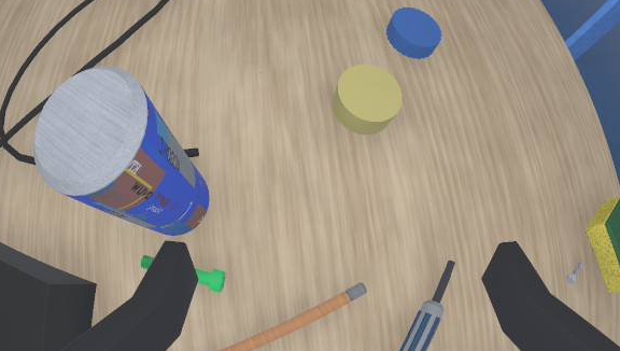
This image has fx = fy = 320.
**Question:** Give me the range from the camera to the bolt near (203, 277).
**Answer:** roughly 19.8 centimeters

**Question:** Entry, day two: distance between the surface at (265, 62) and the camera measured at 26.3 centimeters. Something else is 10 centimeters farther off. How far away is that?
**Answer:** 36.3 centimeters

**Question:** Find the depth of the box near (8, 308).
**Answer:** roughly 12.7 centimeters

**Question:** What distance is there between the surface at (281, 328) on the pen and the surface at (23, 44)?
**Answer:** roughly 39.9 centimeters

